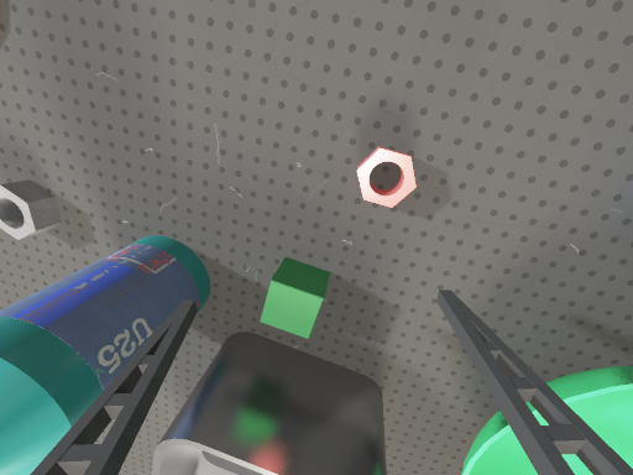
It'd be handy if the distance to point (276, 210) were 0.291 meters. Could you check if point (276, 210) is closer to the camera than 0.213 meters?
Yes.

